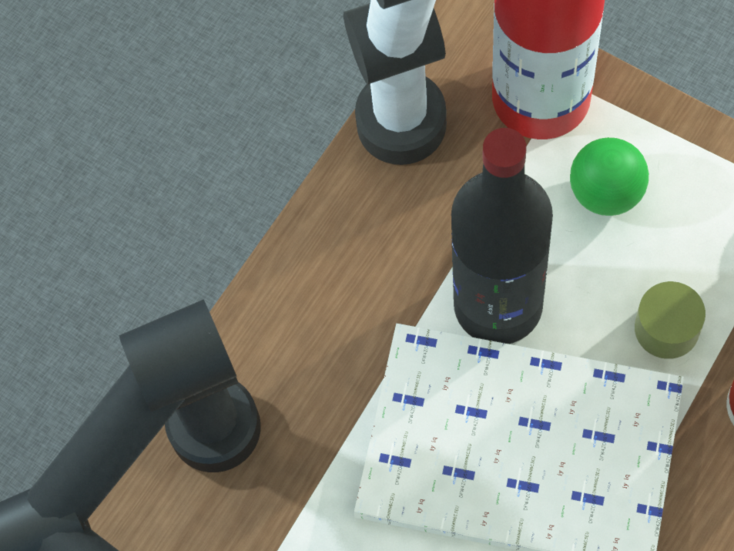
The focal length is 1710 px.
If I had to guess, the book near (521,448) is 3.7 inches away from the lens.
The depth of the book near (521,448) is 54.5 inches.
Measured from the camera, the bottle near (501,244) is 49.3 inches away.
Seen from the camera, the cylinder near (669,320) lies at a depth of 54.9 inches.
